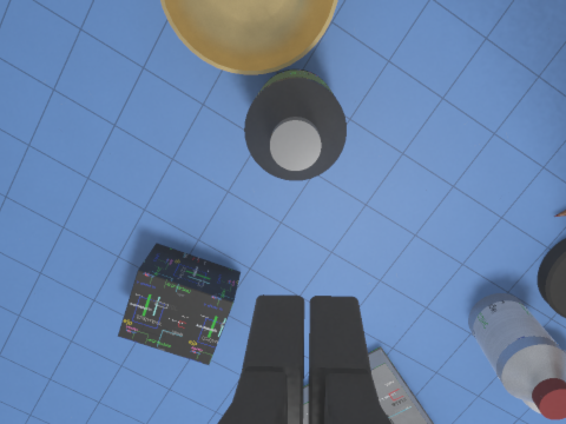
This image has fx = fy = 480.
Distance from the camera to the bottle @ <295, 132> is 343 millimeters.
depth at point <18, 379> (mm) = 651
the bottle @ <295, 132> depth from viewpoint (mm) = 343
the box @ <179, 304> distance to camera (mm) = 521
